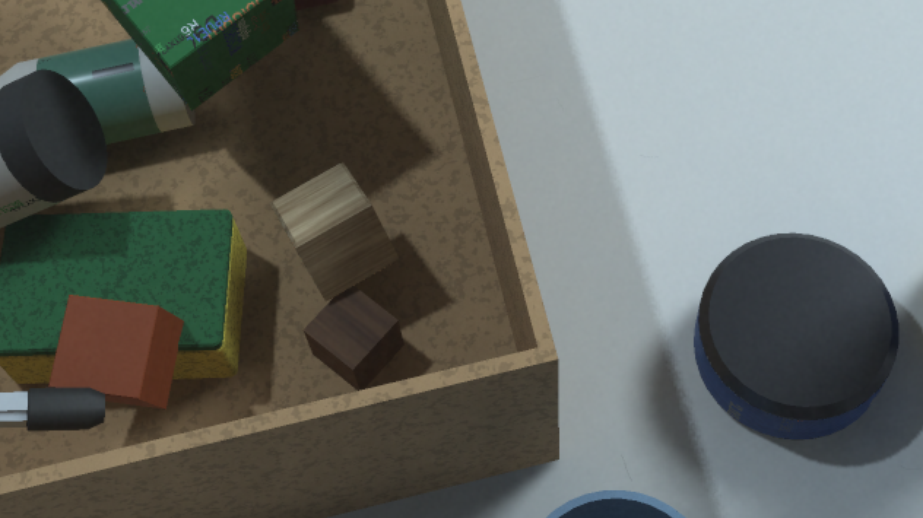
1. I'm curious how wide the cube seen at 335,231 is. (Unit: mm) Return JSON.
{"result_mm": 36}
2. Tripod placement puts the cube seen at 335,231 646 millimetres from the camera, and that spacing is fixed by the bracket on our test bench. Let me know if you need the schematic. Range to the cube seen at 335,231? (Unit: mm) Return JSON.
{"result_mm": 646}
